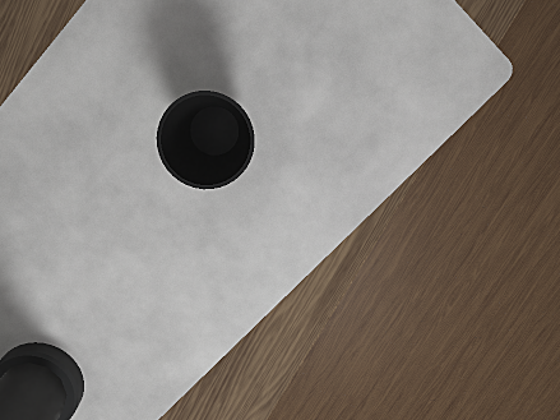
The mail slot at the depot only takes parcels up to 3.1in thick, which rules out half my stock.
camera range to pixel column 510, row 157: 55.4in
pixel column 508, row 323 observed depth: 60in
